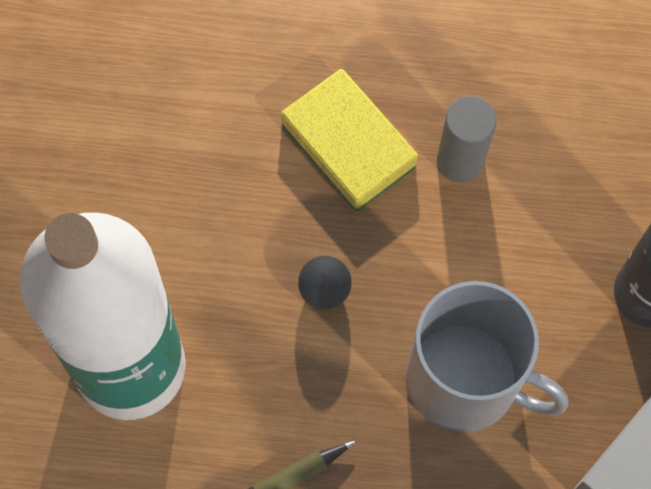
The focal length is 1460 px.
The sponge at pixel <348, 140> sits 119.7 centimetres from the camera.
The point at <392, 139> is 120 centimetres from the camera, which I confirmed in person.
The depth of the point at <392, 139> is 120 centimetres.
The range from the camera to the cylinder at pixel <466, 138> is 113.5 centimetres.
